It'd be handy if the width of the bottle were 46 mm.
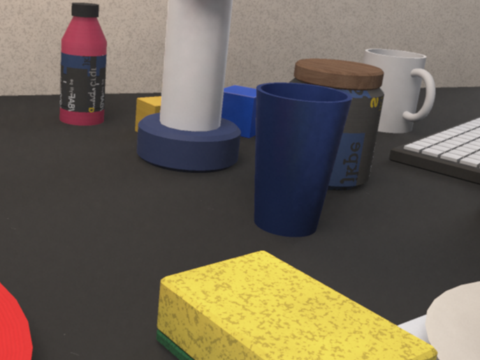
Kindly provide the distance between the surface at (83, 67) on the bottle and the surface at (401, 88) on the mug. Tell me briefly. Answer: They're about 379 mm apart.
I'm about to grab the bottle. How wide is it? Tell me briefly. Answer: Close to 49 mm.
